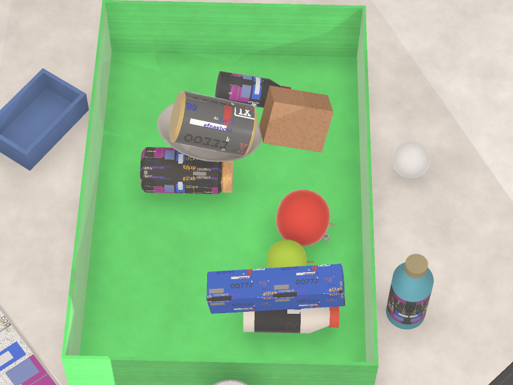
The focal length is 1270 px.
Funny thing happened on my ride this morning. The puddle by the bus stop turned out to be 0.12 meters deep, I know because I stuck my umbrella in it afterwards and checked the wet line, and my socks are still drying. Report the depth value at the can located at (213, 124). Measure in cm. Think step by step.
True size: about 12.2 cm
Endpoints: (171, 115), (255, 132)
Apparent size = sqrt((255 - 171)^2 + (132 - 115)^2) = 86 px
Distance = focal length * true size / apparent size = 1270 * 12.2 / 86 = 180.2 cm
